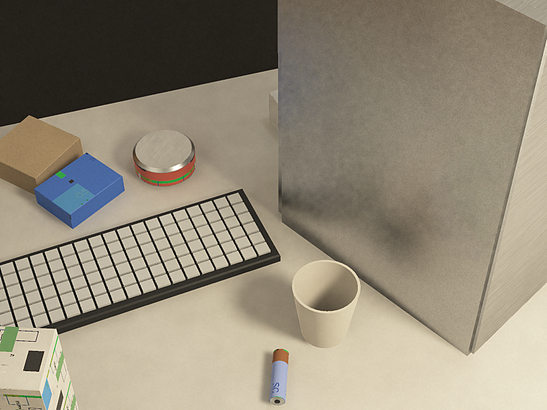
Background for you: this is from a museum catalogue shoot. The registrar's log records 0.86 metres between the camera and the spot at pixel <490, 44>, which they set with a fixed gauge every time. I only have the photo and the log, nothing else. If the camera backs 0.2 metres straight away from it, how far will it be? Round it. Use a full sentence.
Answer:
That would be 1.06 metres.
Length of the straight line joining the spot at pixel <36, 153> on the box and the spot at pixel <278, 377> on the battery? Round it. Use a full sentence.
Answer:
The segment joining the spot at pixel <36, 153> on the box and the spot at pixel <278, 377> on the battery has a length of 0.48 metres.
